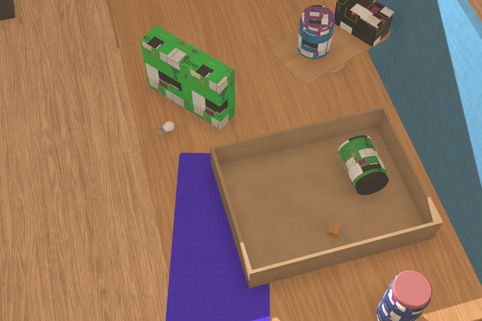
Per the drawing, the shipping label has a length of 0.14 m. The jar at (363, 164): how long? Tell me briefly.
Approximately 0.13 m.

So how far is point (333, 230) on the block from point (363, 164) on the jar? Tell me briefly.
Close to 0.15 m.

